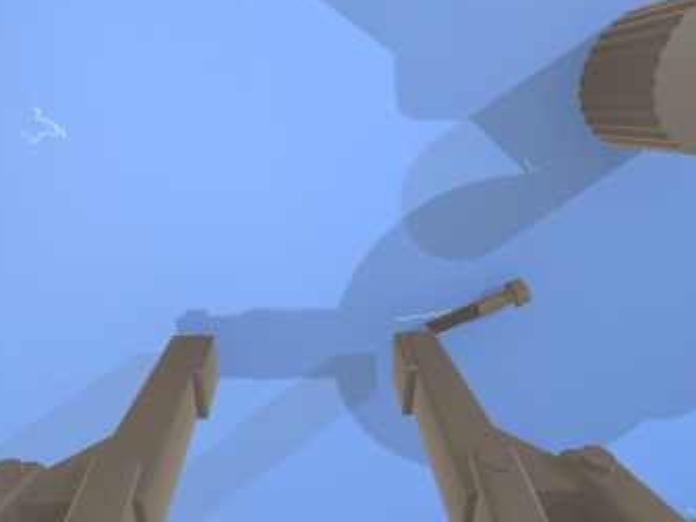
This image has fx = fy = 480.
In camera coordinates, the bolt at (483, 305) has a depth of 115 millimetres.
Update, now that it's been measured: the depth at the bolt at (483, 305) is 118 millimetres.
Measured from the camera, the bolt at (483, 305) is 118 millimetres away.
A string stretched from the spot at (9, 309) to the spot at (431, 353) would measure 101 millimetres.
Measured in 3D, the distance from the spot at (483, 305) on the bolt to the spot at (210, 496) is 94 millimetres.
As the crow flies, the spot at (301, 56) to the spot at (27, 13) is 54 millimetres.
